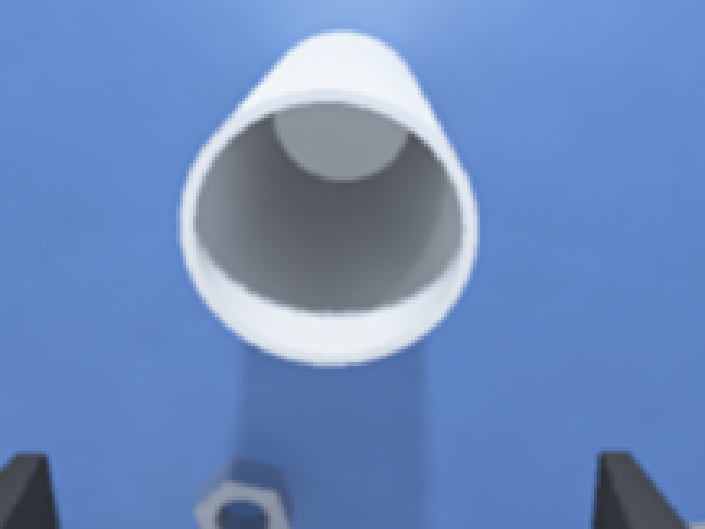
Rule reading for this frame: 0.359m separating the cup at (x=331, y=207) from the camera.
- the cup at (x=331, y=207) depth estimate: 0.359m
